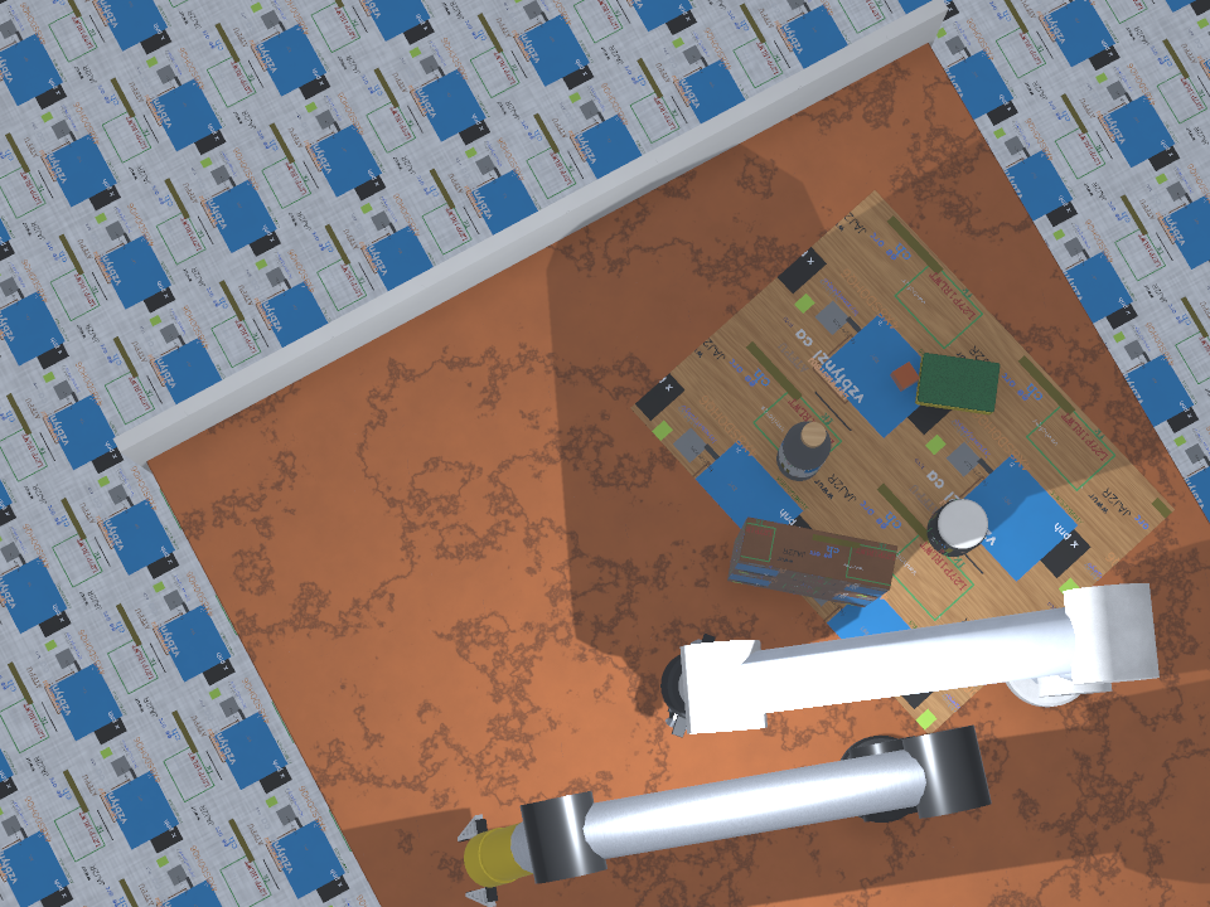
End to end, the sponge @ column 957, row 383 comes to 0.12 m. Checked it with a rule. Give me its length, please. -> 0.12 m.
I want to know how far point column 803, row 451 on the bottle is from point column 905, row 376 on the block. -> 0.29 m.
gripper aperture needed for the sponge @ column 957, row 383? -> 0.08 m.
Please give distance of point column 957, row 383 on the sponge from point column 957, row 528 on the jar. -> 0.25 m.
